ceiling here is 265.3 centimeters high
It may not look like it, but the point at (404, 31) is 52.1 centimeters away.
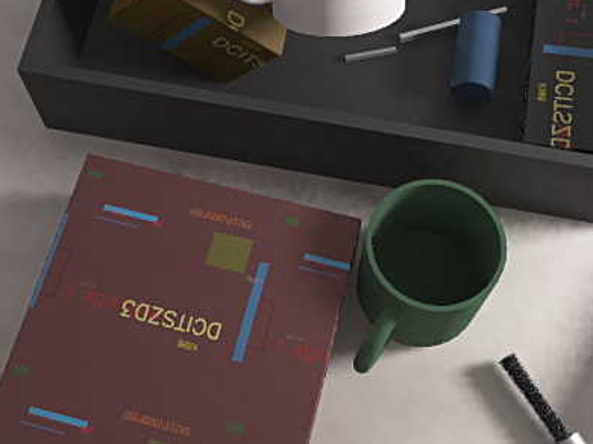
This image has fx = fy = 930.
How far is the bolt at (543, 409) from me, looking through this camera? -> It's 43.7 centimeters away.
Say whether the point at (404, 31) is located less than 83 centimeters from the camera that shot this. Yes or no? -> Yes.
